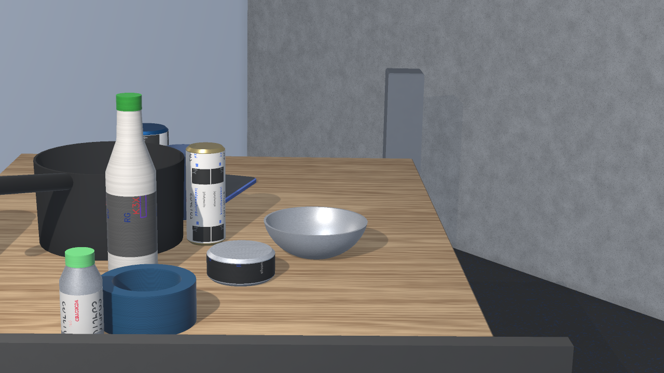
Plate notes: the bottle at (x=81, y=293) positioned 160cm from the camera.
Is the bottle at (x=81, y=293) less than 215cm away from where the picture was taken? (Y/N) Y
